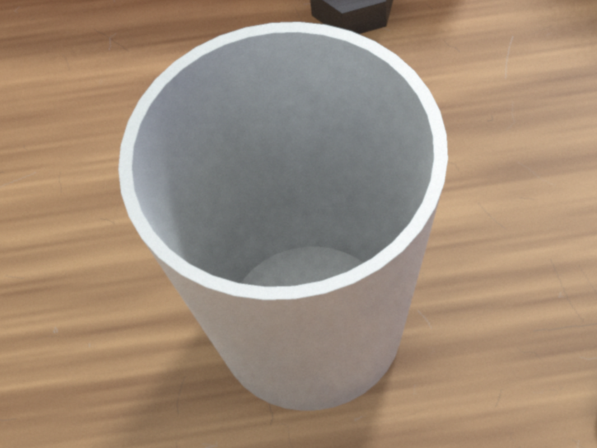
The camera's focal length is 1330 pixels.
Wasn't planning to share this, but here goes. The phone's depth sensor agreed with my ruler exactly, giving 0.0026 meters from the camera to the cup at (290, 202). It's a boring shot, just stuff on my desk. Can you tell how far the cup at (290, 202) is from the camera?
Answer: About 0.378 meters, going by the photo. Is 0.0026 meters a typo?
